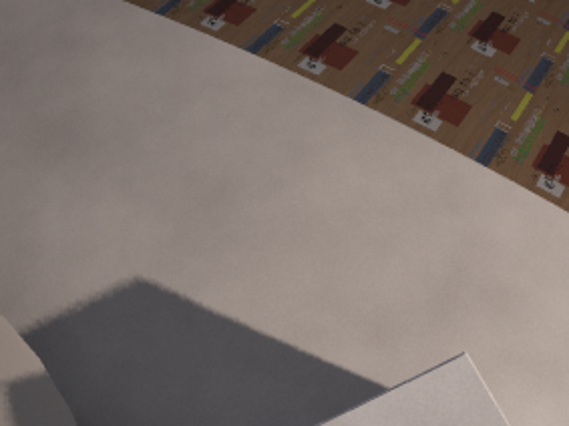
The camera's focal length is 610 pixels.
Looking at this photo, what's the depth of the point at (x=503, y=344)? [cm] 19 centimetres
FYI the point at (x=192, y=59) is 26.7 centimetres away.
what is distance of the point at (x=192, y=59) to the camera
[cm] 26.7 centimetres
